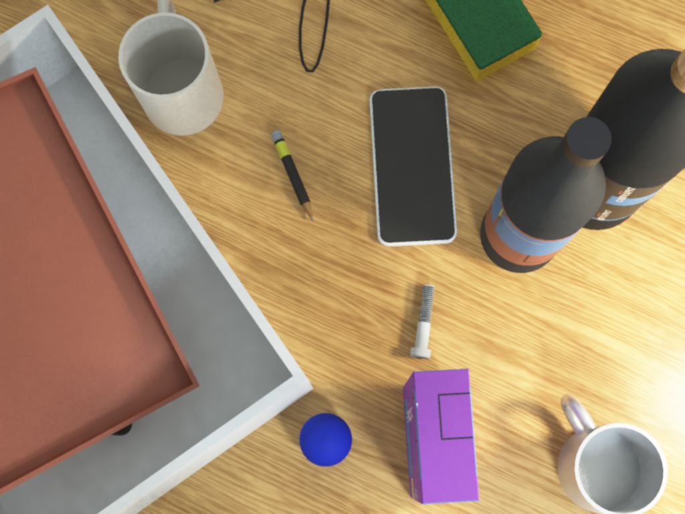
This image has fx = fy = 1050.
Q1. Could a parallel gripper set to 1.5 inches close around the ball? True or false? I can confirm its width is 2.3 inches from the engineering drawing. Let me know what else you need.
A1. False

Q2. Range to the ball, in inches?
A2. 45.8

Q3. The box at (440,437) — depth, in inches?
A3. 39.3

